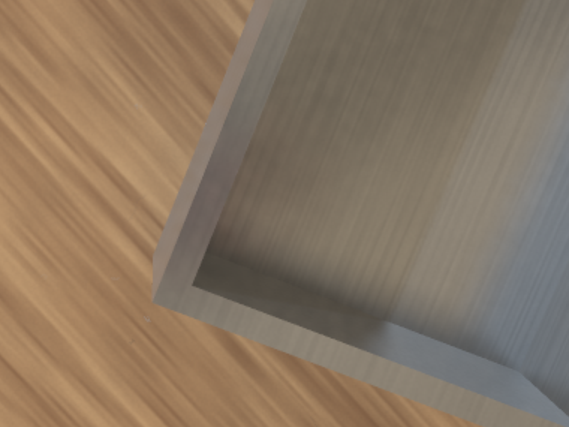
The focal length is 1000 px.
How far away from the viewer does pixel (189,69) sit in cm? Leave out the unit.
25.2
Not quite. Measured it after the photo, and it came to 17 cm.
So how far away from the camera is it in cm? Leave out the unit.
17
